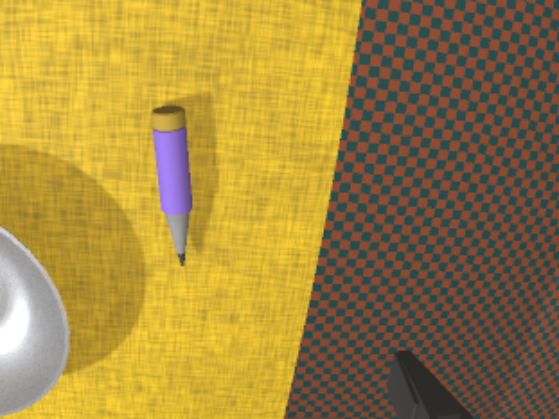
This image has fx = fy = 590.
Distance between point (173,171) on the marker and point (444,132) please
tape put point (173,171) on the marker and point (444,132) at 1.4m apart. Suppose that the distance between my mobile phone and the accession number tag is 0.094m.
According to the information above, 1.4m.

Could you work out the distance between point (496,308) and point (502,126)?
0.666m

